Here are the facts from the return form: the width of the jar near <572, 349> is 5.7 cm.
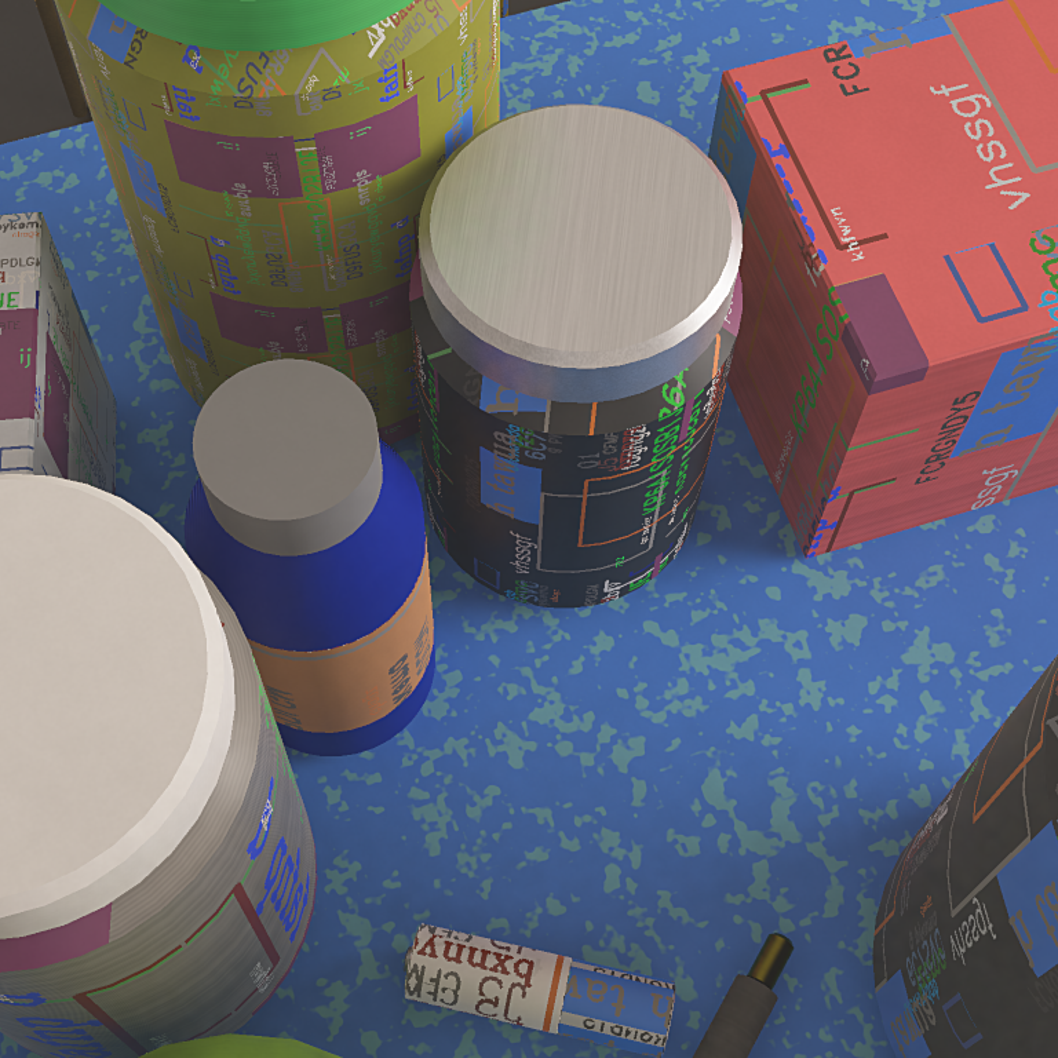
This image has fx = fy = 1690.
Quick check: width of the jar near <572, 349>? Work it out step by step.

Physical span = 5.7 cm (as stated)
No estimate is needed, so the answer is 5.7 cm.
